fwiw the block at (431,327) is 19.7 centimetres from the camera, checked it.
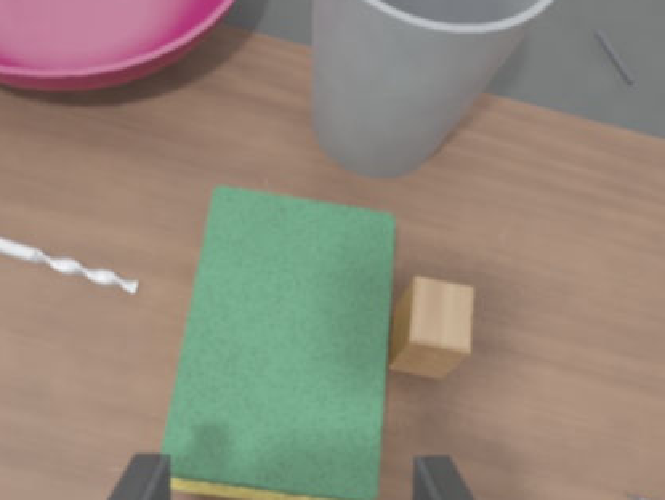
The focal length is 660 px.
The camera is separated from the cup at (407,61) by 18.9 centimetres.
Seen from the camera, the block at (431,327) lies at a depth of 19.7 centimetres.
